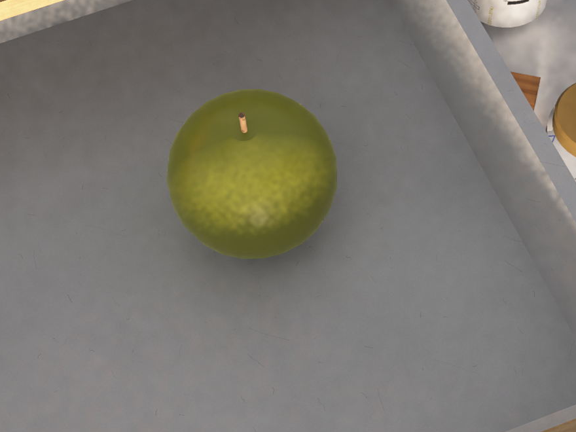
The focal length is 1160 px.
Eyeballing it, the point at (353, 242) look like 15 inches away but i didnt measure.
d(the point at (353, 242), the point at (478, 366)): 3 inches
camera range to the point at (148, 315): 19.1 inches
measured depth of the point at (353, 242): 19.5 inches
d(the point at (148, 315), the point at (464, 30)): 6.9 inches
